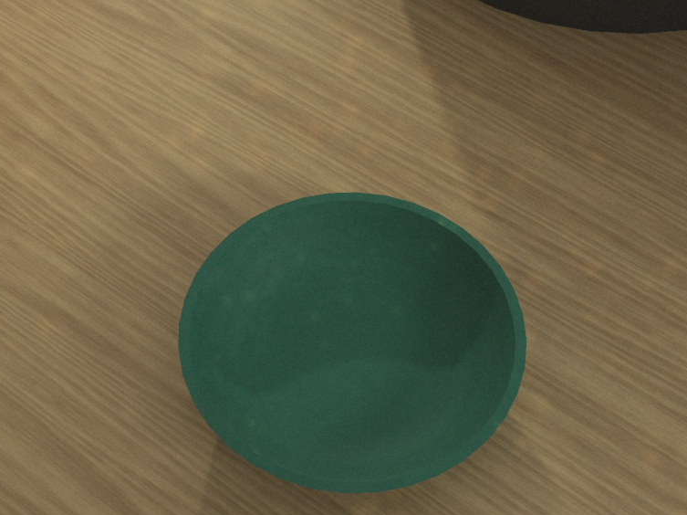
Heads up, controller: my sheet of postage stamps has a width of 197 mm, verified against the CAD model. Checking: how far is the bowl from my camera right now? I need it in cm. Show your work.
Actual size ~ 9.5 cm
Opposite edges: (179, 342), (525, 342)
Size in pixels = 525 - 179 = 346 px
Focal length ~ 1110 px
Distance = focal length * actual size / size in pixels = 1110 * 9.5 / 346 = 30.5 cm
